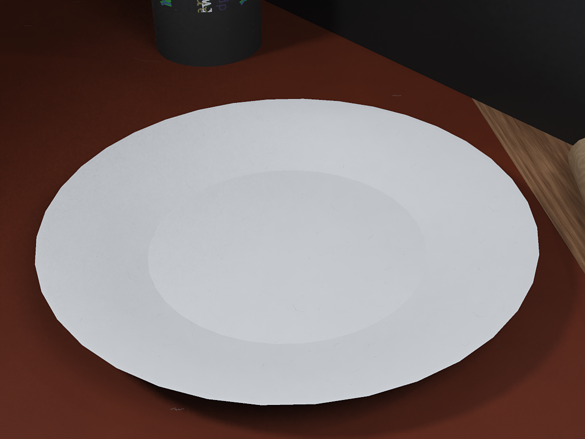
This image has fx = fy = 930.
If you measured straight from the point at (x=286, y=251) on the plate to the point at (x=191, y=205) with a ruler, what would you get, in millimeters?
Around 66 mm
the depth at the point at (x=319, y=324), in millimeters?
Around 422 mm
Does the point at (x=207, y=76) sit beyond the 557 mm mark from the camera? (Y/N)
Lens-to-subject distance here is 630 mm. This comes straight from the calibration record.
Y
